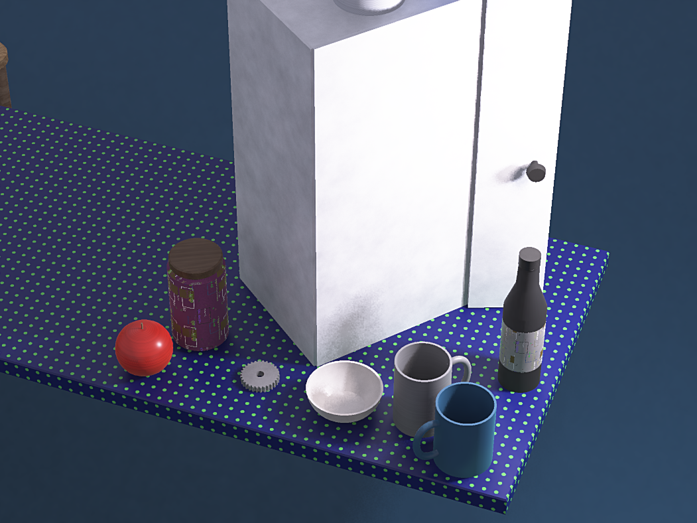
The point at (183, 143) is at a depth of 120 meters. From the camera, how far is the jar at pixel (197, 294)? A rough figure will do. 2.6 meters
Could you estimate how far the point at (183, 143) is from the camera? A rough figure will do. Roughly 4.1 meters. The 120 meters figure must have the wrong number or unit.
